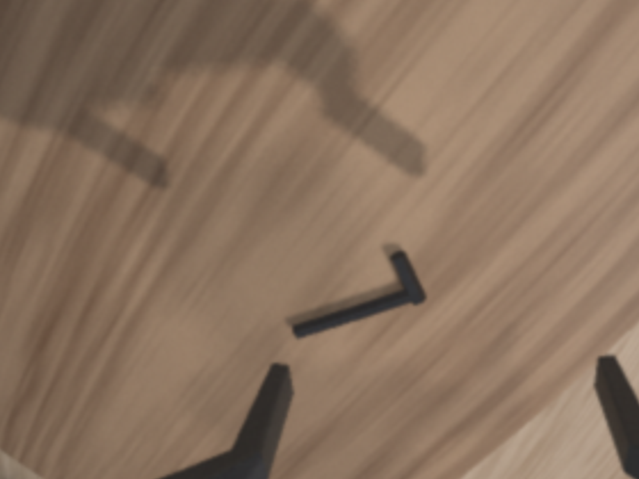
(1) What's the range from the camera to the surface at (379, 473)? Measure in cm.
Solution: 22.9
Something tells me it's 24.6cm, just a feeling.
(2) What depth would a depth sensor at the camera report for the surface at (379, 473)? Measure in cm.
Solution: 22.9
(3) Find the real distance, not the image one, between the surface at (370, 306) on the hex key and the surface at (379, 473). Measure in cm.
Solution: 8.1
